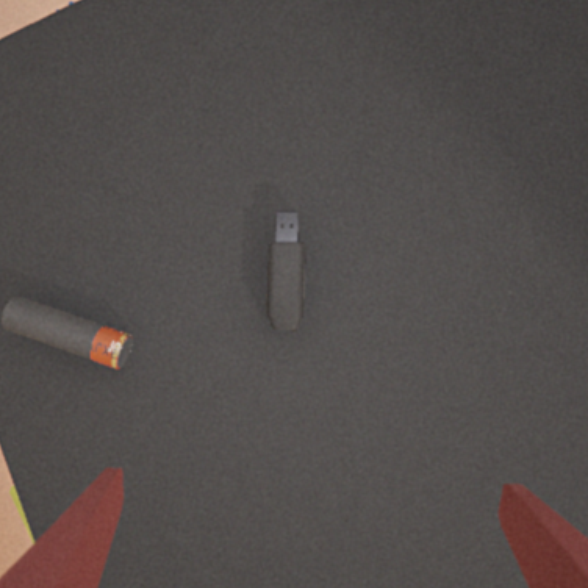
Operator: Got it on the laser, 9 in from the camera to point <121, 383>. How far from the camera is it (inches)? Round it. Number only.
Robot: 9
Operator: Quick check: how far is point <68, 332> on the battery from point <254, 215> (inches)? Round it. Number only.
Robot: 3
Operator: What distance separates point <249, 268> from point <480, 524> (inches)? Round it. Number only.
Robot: 5
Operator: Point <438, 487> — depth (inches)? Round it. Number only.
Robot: 9
